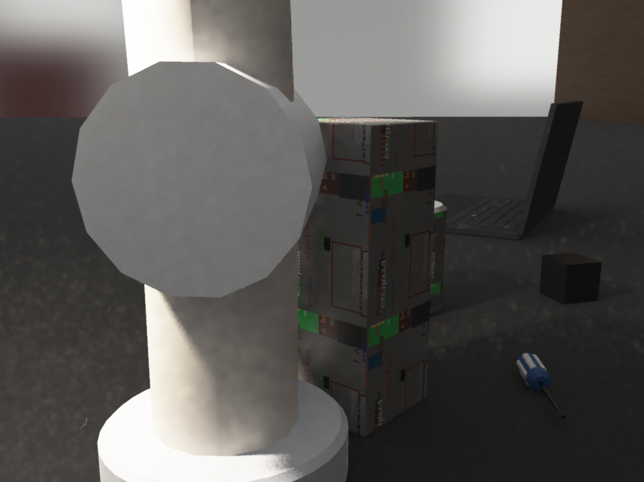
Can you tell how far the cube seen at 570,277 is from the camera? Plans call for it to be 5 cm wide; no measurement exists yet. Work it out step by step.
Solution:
Physical size ≈ 6.0 cm
Endpoints: (540, 276), (599, 280)
Apparent size = sqrt((599 - 540)^2 + (280 - 276)^2) = 59 px
Focal length ≈ 670 px
Distance = focal length * physical size / apparent size = 670 * 6.0 / 59 = 68.1 cm
